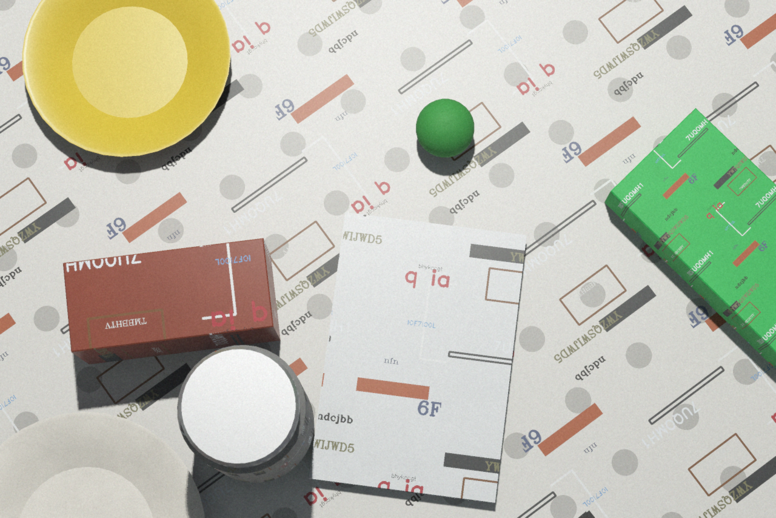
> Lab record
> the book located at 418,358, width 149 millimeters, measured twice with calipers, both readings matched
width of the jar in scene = 94 millimeters
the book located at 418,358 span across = 149 millimeters
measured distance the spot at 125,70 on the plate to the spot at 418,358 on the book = 345 millimeters
